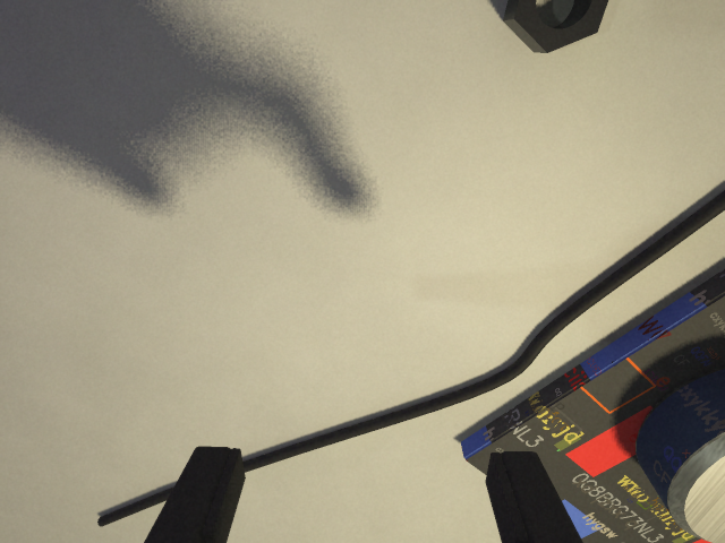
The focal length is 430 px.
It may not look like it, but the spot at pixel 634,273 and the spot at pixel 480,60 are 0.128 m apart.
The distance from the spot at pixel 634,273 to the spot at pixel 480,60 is 0.128 m.
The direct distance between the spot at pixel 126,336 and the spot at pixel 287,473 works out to 0.143 m.
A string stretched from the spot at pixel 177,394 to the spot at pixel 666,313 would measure 0.285 m.
